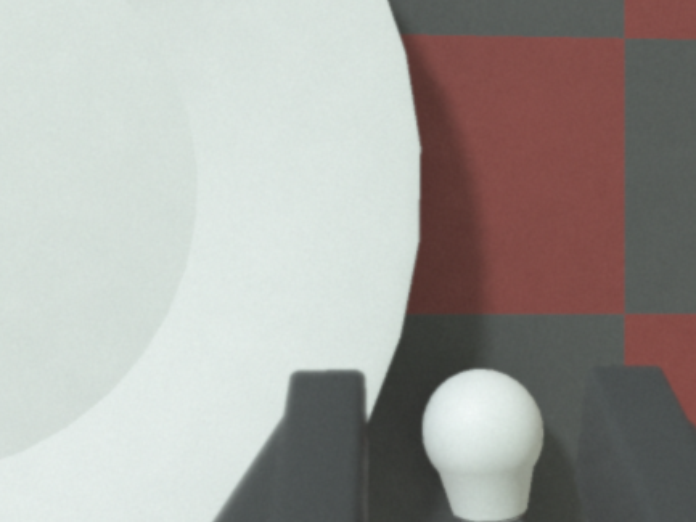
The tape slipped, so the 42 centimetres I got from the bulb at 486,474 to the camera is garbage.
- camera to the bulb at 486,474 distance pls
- 14.5 centimetres
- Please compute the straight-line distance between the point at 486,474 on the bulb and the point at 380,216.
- 4.9 centimetres
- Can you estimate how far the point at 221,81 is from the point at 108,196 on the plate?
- 3.1 centimetres
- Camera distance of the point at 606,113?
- 16.5 centimetres
